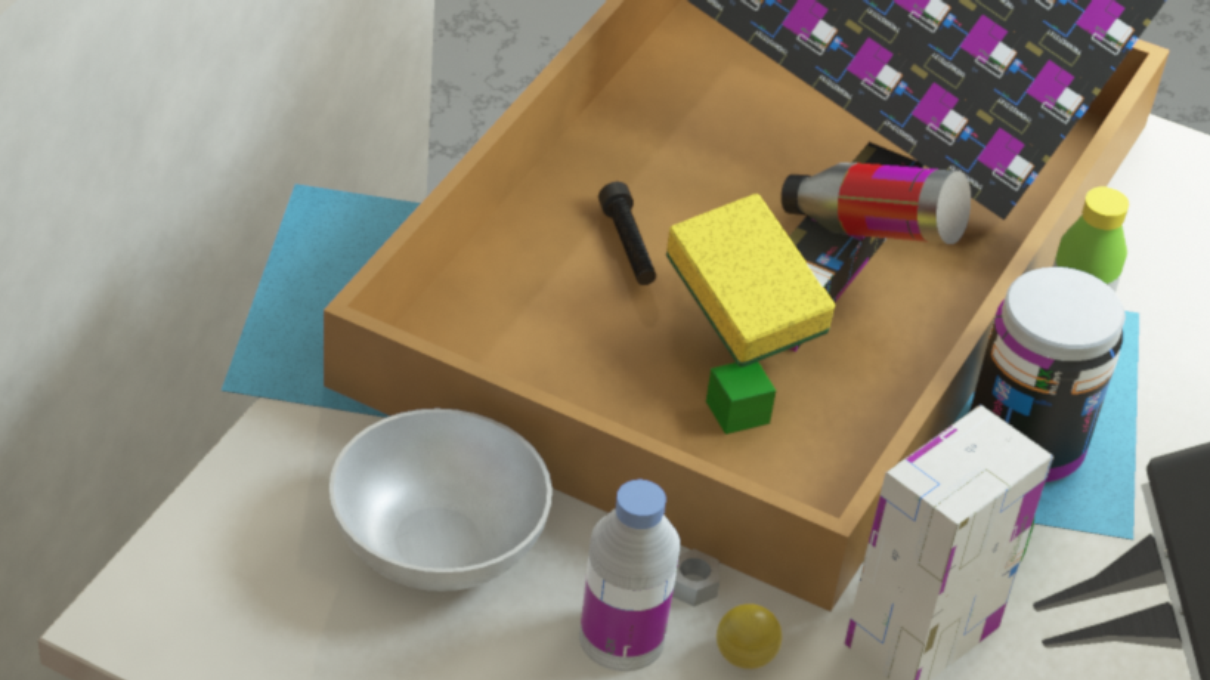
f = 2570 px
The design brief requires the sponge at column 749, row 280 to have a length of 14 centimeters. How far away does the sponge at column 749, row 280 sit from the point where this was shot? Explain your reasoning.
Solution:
Actual size ≈ 11.9 cm
Edges: (705, 213), (793, 346)
Size in pixels = √((793 - 705)² + (346 - 213)²) = 159 px
Depth = focal length · actual size / size in pixels = 2570 · 11.9 / 159 = 192.3 cm
